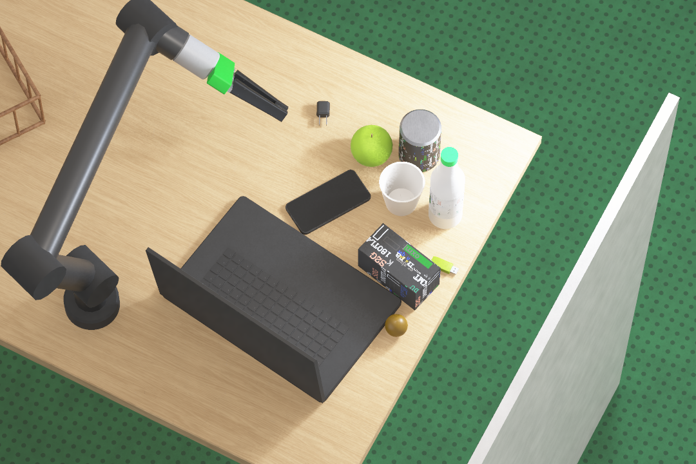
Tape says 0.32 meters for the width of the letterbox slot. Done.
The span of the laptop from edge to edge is 0.35 meters.
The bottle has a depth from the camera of 5.34 meters.
